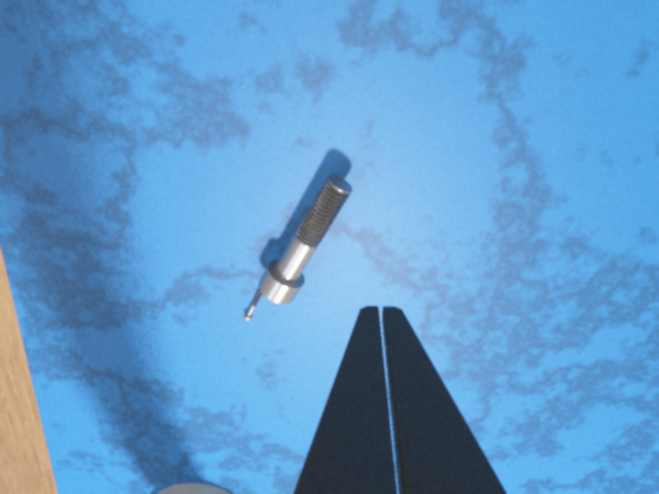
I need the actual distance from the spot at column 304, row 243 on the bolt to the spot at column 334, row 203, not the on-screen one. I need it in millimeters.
31 millimetres
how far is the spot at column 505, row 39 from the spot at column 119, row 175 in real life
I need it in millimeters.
216 millimetres
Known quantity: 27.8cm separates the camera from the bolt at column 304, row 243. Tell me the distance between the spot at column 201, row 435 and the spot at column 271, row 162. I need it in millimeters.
260 millimetres
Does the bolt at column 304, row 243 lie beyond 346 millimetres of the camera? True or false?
false
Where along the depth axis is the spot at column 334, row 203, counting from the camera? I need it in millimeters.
264 millimetres
